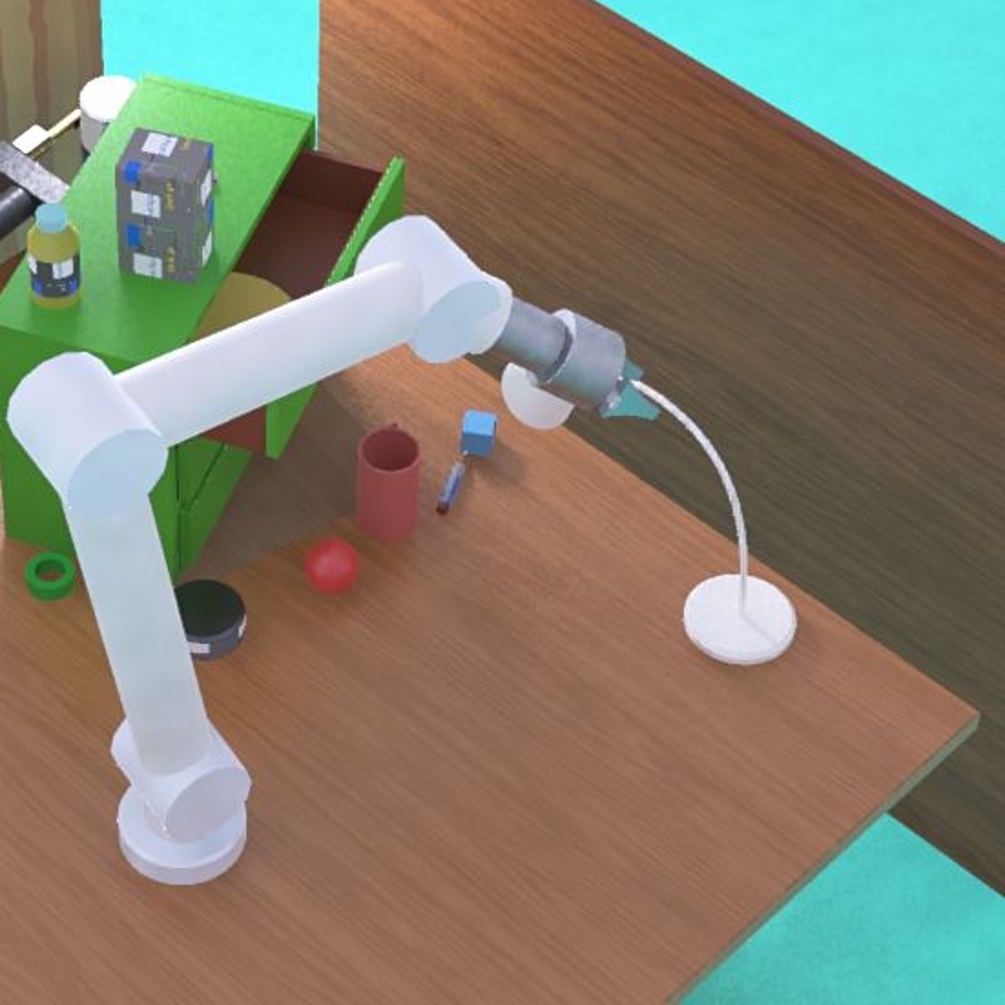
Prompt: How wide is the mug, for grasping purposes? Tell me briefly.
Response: The mug: about 0.2 feet.

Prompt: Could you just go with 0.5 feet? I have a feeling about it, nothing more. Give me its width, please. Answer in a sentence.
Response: I'd put it at 0.2 feet.

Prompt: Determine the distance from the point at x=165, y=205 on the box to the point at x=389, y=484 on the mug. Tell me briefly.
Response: Roughly 1.3 feet in a straight line.

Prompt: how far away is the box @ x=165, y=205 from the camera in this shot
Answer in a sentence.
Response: The box @ x=165, y=205 sits about 9.7 feet away.

